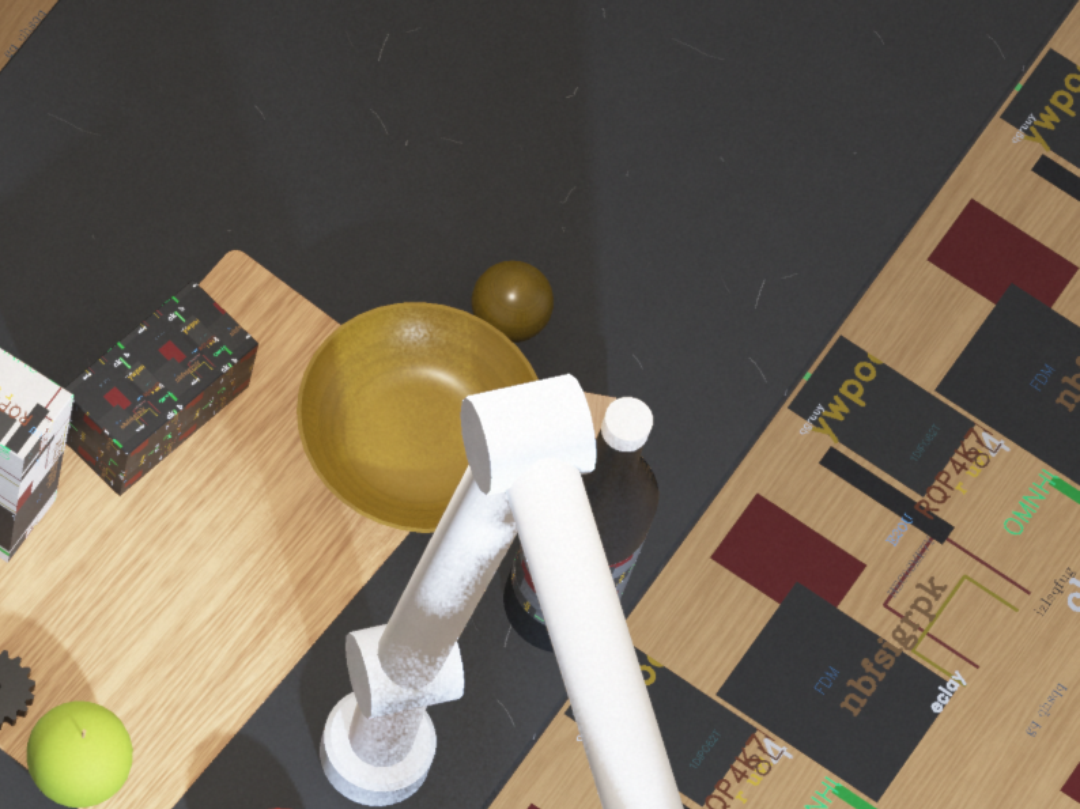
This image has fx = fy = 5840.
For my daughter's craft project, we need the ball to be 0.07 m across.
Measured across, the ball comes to 0.06 m.
